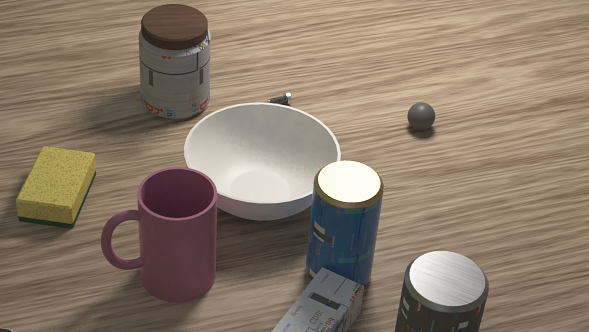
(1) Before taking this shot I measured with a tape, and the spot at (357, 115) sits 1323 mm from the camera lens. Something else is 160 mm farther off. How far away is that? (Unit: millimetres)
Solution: It works out to 1483 mm.
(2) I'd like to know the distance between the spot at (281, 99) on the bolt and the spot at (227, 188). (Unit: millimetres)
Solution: From the spot at (281, 99) on the bolt to the spot at (227, 188) it is 166 mm.
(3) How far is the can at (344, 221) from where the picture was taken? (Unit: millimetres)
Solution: The can at (344, 221) sits 1035 mm from the camera.
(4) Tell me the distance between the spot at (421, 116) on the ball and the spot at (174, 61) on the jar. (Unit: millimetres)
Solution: A straight line from the spot at (421, 116) on the ball to the spot at (174, 61) on the jar would be 288 mm long.
